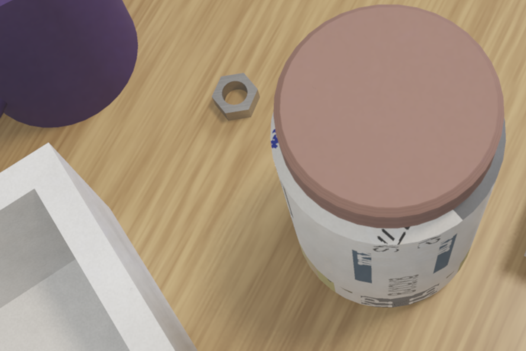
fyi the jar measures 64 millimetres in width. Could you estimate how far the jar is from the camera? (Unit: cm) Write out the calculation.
True size = 6.4 cm (your figure)
Opposite edges: (271, 141), (499, 169)
Size in pixels = sqrt((499 - 271)^2 + (169 - 141)^2) = 230 px
Focal length ≈ 950 px
Depth = focal length * true size / size in pixels = 950 * 6.4 / 230 = 26.4 cm
